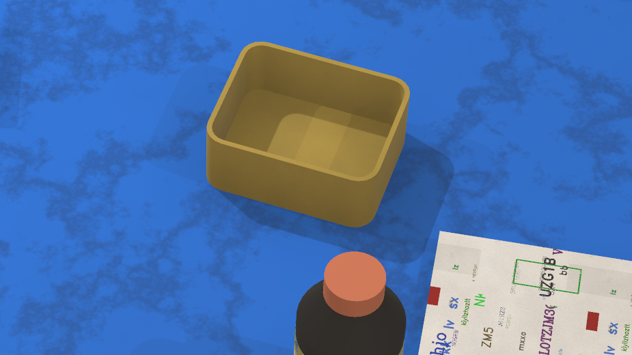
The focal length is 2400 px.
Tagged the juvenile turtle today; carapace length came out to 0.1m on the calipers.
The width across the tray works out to 0.1m.
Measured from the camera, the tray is 1.36m away.
